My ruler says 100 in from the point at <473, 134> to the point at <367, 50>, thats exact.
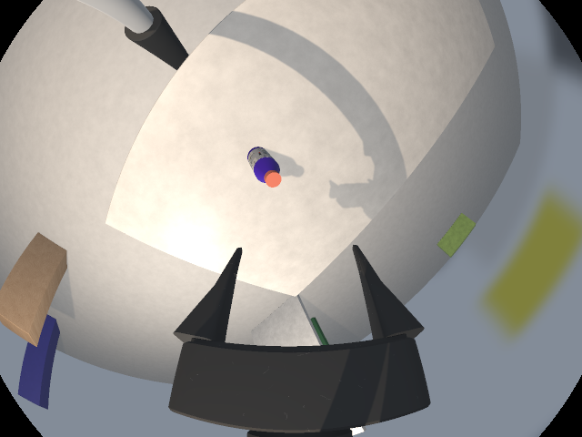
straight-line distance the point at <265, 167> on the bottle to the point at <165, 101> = 12 in
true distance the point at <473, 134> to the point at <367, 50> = 100 in
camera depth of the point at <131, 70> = 25 in
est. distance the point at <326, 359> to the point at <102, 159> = 55 in
